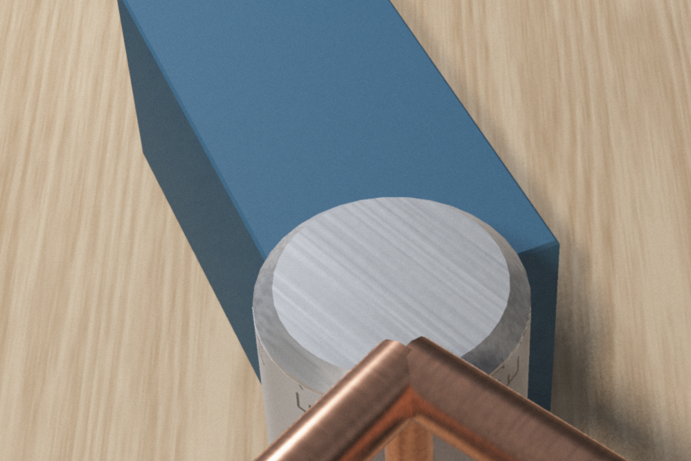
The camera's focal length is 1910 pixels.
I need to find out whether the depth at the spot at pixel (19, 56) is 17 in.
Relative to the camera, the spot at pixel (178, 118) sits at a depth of 19.9 in.
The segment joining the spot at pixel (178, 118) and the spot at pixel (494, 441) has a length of 9.8 in.
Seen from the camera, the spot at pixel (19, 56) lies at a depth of 24.2 in.
